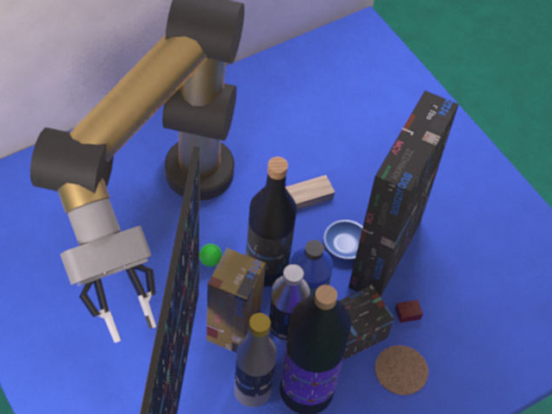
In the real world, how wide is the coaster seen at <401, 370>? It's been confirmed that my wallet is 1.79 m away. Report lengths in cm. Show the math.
Distance ≈ 171.8 cm
Opposite edges: (377, 358), (426, 382)
Size in the image = √((426 - 377)² + (382 - 358)²) = 55 px
Focal length ≈ 1050 px
Actual size = distance · size in the image / focal length = 171.8 · 55 / 1050 = 9.0 cm
